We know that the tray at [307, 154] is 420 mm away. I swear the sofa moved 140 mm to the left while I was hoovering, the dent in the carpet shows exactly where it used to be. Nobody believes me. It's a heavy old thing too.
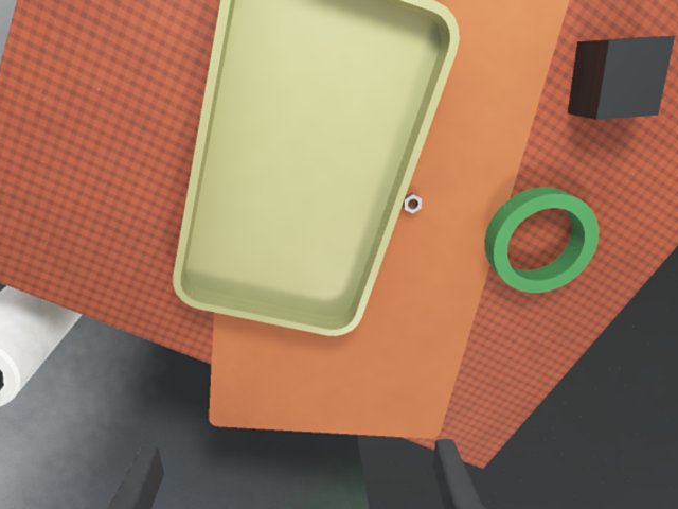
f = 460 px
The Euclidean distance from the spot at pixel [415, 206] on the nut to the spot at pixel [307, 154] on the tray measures 115 mm.
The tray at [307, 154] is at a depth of 420 mm.
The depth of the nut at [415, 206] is 447 mm.
